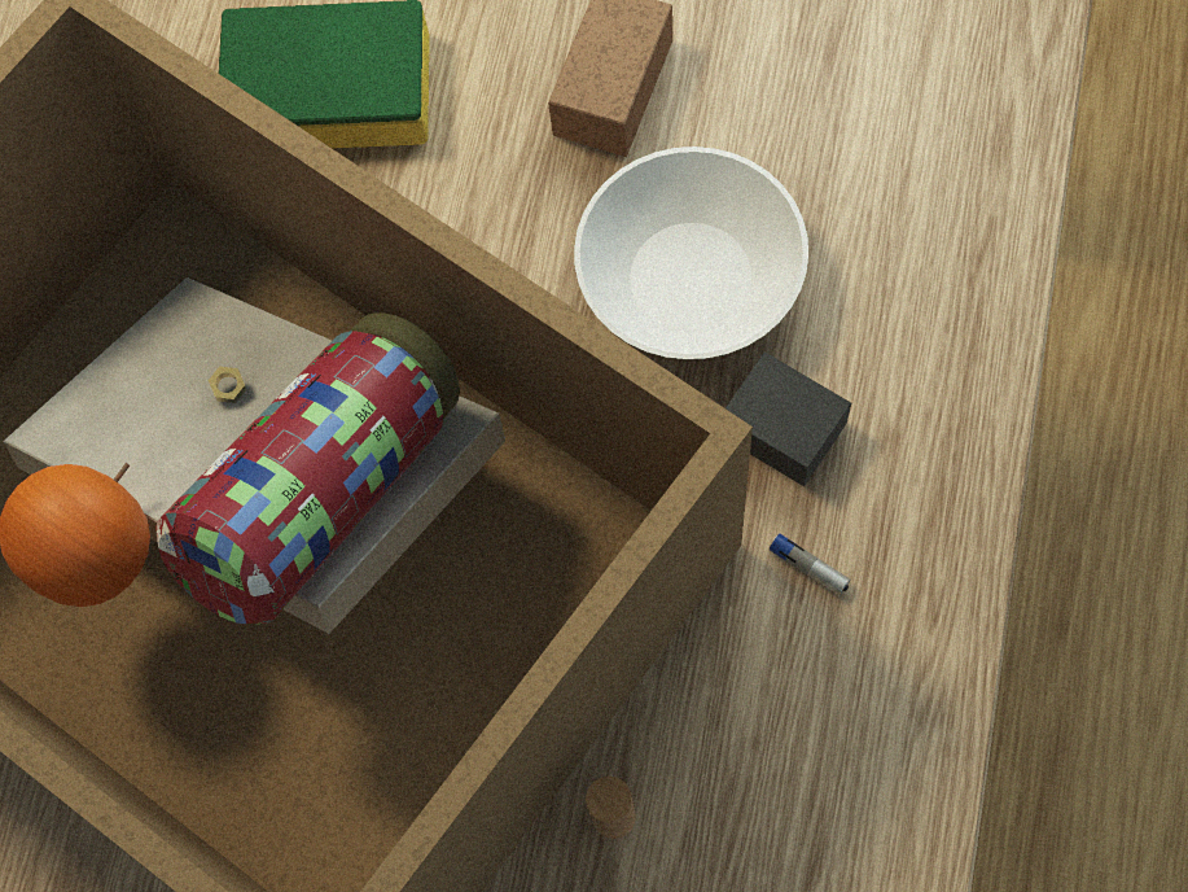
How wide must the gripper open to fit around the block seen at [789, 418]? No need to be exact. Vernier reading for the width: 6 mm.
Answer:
About 6 centimetres, going by the photo. Is 6 mm a typo?
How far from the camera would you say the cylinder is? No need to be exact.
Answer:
82 centimetres
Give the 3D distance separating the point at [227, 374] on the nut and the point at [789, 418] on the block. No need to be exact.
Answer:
29 centimetres
